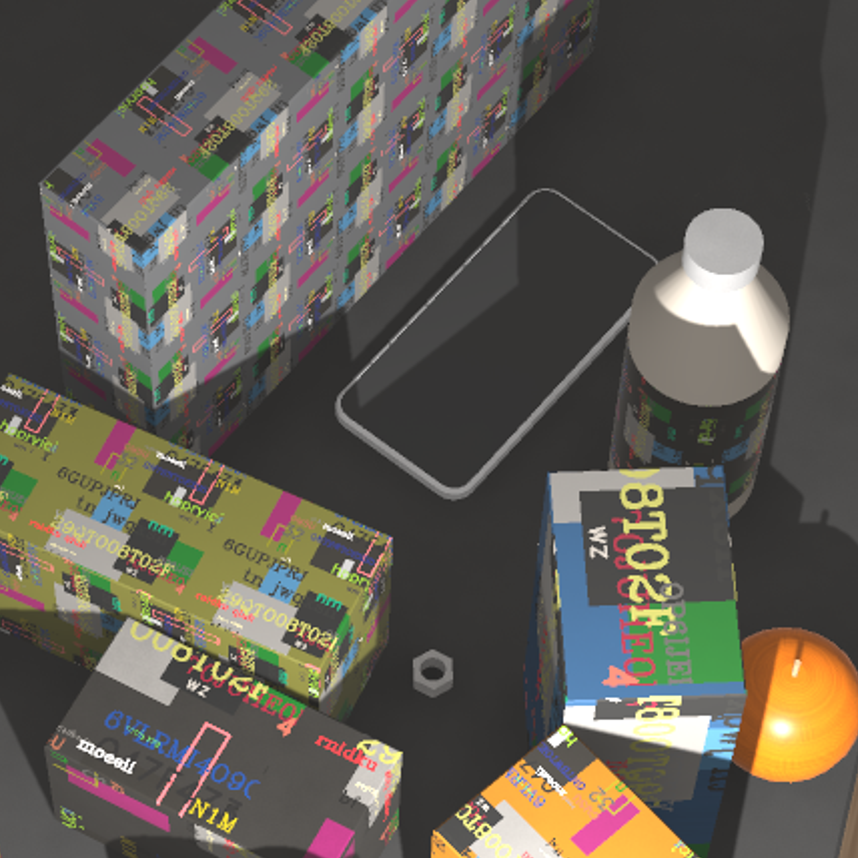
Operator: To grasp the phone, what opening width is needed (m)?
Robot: 0.07
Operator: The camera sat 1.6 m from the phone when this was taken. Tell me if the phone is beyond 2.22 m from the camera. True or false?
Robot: false
